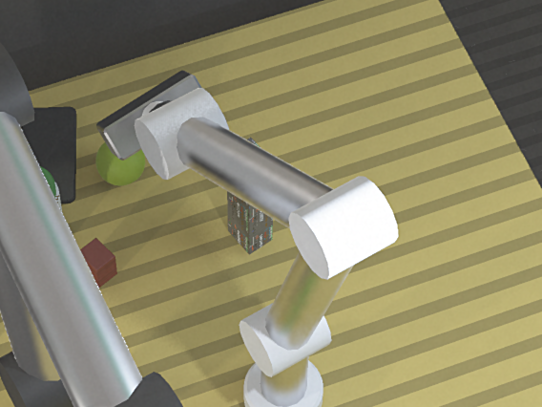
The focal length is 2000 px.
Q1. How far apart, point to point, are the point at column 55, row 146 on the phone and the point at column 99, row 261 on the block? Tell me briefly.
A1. About 0.22 m.

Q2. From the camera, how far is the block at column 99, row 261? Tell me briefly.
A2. The block at column 99, row 261 sits about 2.61 m away.

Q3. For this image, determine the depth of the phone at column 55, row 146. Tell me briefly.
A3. 2.76 m.

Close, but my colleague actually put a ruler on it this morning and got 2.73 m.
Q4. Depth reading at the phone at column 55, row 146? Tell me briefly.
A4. 2.73 m, going by the figure you gave.

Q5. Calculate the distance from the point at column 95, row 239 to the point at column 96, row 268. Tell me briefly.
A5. 0.04 m

